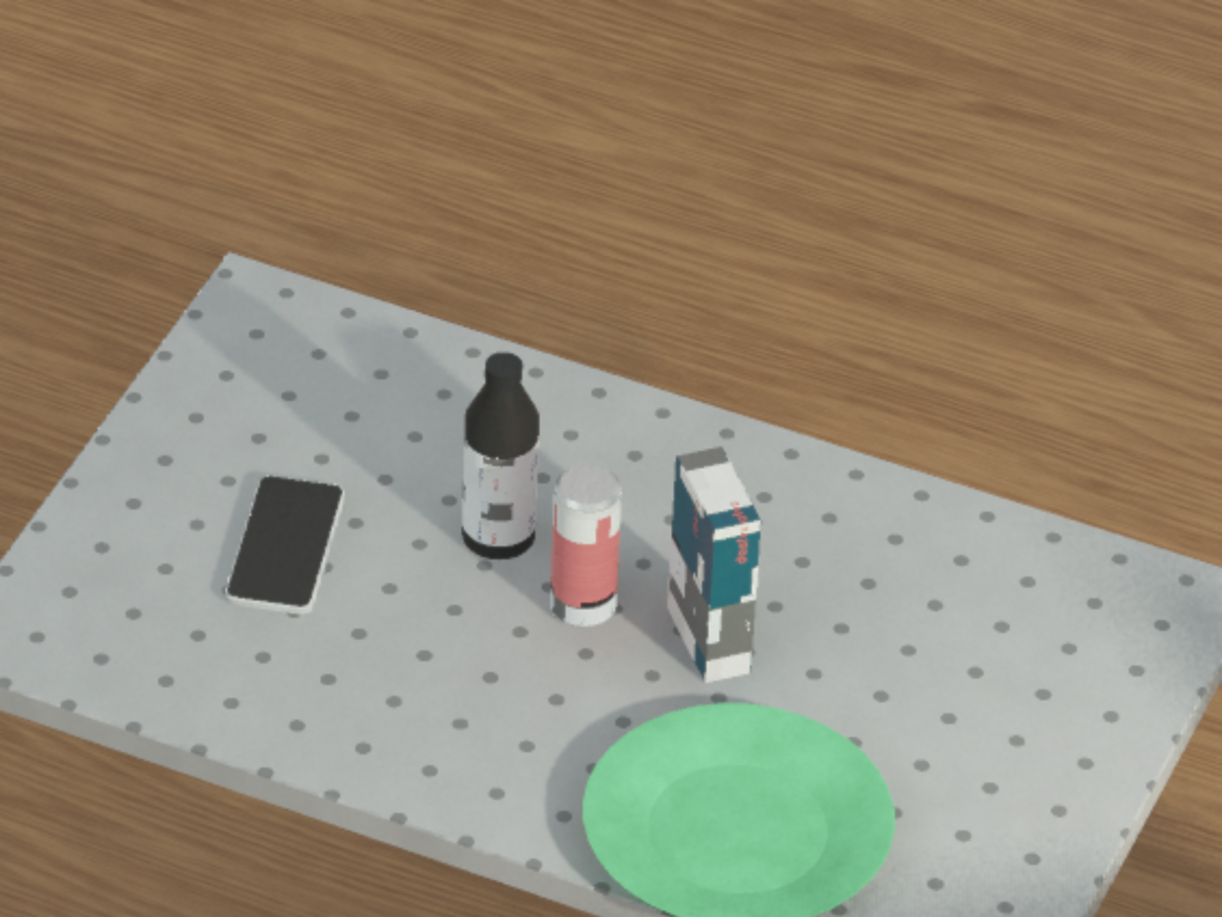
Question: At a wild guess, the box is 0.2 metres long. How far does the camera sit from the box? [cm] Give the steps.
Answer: True size ≈ 19.0 cm
Endpoints: (707, 681), (720, 448)
Apparent size = √((720 − 707)² + (681 − 448)²) = 233 px
Focal length ≈ 6720 px
Depth = focal length × true size / apparent size = 6720 × 19.0 / 233 = 548.0 cm
